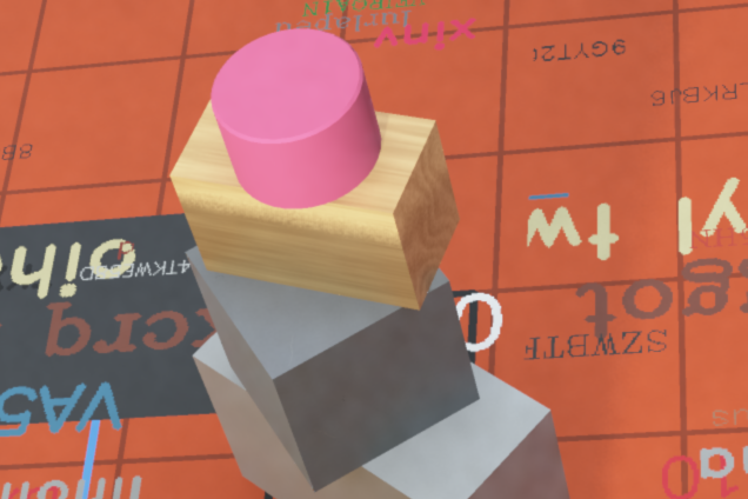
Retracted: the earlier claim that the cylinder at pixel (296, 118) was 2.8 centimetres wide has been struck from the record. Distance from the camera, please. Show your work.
Physical size ≈ 3.2 cm
Opposite edges: (224, 144), (370, 93)
Size in pixels = √((370 - 224)² + (144 - 93)²) = 155 px
Focal length ≈ 2270 px
Depth = focal length × physical size / size in pixels = 2270 × 3.2 / 155 = 46.9 cm
